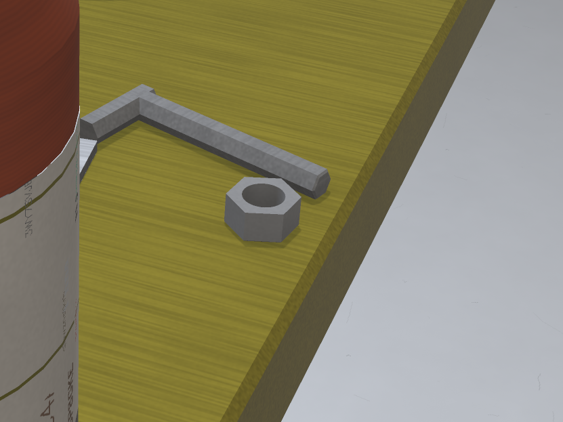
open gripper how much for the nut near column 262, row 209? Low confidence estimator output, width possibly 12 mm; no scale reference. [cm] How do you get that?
Distance from the camera ≈ 30.2 cm
Opposite edges: (225, 208), (300, 211)
Apparent size = √((300 - 225)² + (211 - 208)²) = 75 px
Focal length ≈ 1540 px
Physical size = distance from the camera × apparent size / focal length = 30.2 × 75 / 1540 = 1.5 cm
